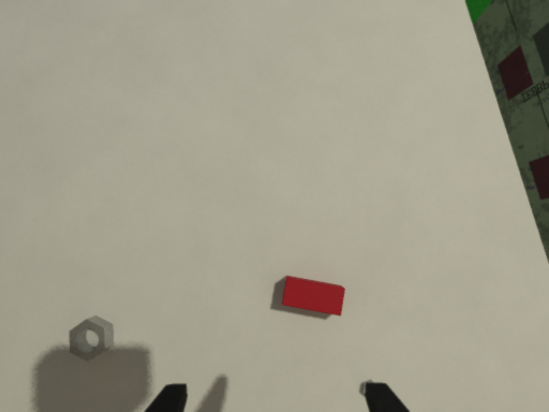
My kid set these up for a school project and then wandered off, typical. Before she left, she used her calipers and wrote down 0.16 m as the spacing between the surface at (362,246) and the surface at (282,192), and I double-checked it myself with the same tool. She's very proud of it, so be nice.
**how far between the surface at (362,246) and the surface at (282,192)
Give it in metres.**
According to the information above, 0.16 m.

